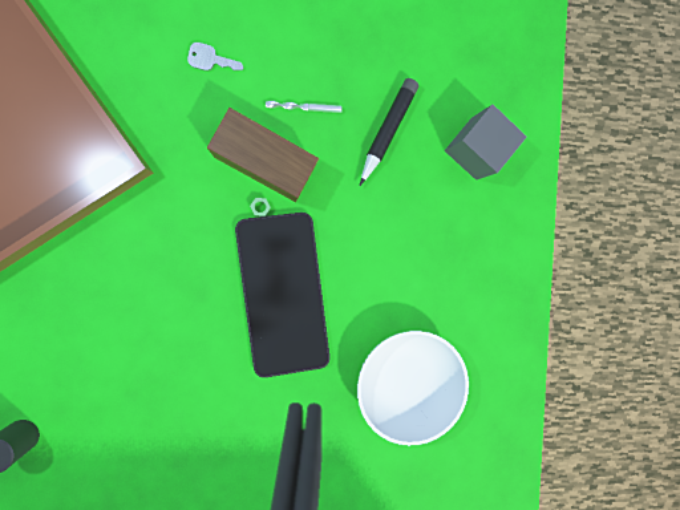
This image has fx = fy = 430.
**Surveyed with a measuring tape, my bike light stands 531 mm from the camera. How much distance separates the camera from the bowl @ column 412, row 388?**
429 mm.

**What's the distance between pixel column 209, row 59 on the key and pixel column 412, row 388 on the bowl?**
365 mm.

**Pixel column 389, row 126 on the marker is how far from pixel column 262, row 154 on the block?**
125 mm.

